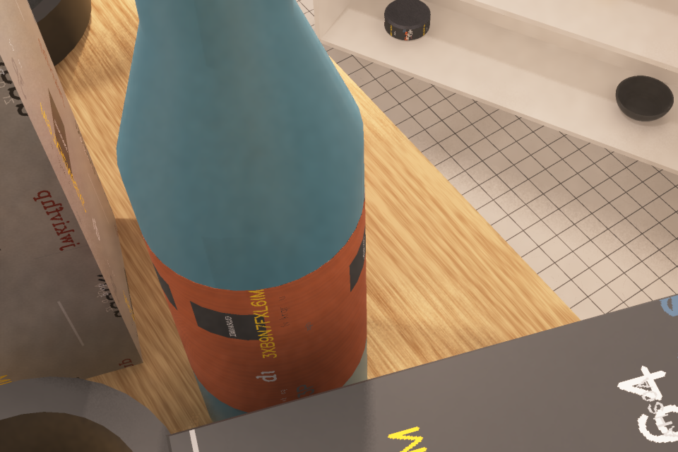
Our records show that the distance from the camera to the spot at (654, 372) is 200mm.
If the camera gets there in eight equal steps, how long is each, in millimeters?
25mm.

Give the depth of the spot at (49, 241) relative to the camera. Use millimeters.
Roughly 233mm.

